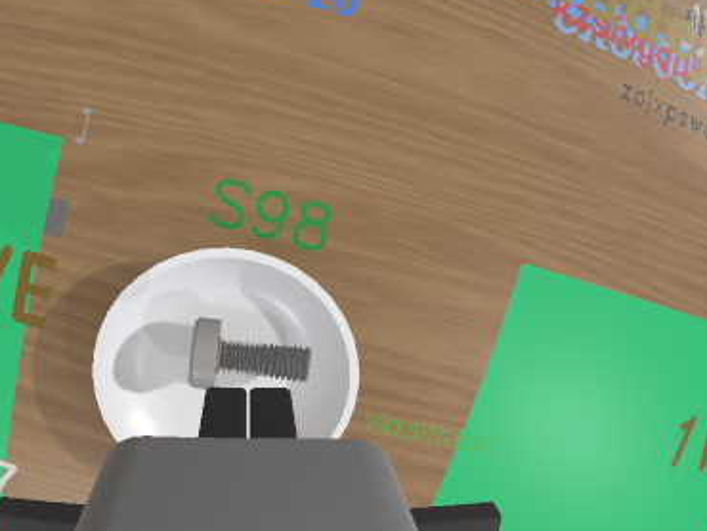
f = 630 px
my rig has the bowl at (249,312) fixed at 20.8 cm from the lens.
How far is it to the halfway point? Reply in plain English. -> Going by the figure you gave, it's 10.4 cm.
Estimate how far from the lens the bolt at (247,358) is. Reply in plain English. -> Relative to the camera, the bolt at (247,358) sits at a depth of 19.4 cm.
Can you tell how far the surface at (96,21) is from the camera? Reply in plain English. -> Along the camera's viewing axis, the surface at (96,21) is 18.6 cm out.
